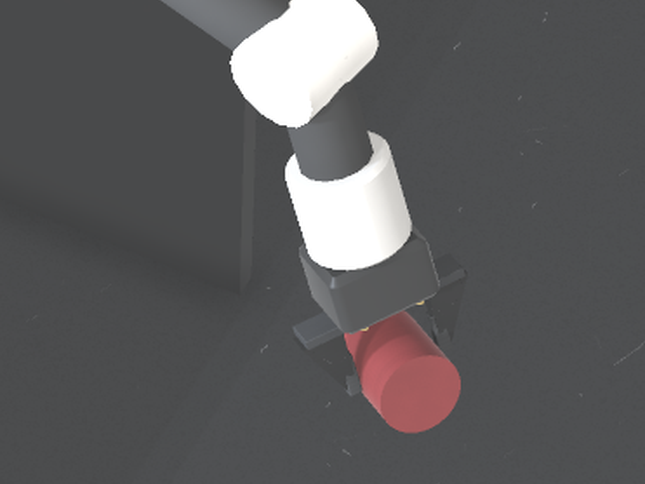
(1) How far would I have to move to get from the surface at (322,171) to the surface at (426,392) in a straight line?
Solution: 0.16 metres.
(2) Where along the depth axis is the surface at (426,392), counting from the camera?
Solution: 3.15 metres.
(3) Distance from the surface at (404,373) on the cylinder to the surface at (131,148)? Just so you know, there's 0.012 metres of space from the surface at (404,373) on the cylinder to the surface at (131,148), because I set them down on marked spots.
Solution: 0.012 metres can't be right. It looks like about 1.22 metres.
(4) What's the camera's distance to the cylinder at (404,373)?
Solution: 3.14 metres.
